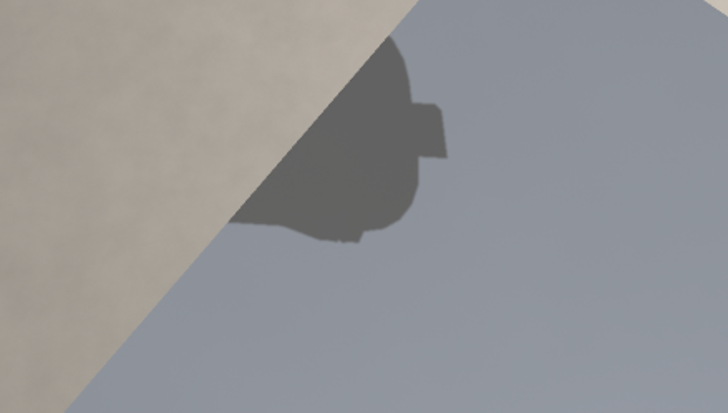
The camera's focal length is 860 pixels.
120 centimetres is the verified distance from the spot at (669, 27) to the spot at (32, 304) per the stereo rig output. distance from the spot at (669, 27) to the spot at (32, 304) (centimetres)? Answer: 120
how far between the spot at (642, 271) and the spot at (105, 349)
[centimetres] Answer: 113.4
